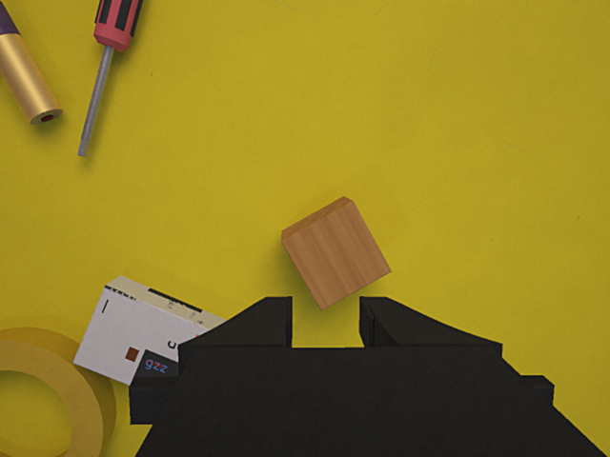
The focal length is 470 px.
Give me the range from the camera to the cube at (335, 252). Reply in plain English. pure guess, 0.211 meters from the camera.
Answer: 0.265 meters, roughly.
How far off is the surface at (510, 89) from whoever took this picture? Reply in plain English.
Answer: 0.304 meters or so.
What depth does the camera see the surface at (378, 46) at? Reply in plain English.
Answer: It's about 0.297 meters away.
